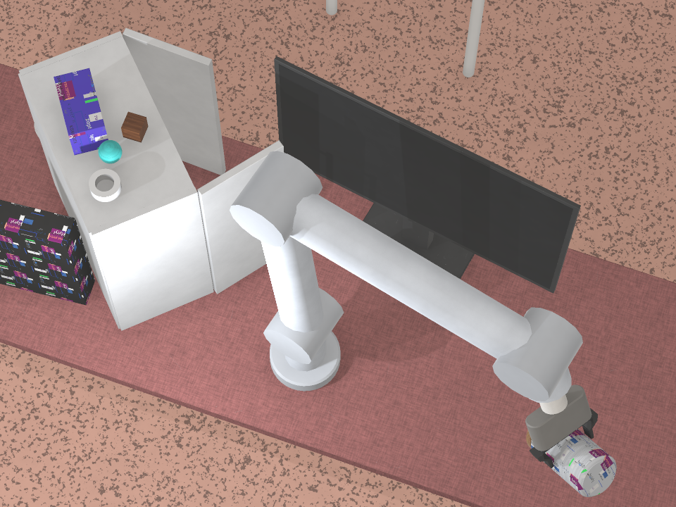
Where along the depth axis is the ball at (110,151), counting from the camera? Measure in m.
2.86
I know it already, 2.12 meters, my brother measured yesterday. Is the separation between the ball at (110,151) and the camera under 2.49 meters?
Yes.
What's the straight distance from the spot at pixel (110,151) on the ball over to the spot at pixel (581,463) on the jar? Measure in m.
0.69
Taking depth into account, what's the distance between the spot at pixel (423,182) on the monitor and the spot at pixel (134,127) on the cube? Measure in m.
0.38
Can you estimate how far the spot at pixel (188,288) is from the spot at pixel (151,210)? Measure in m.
0.27
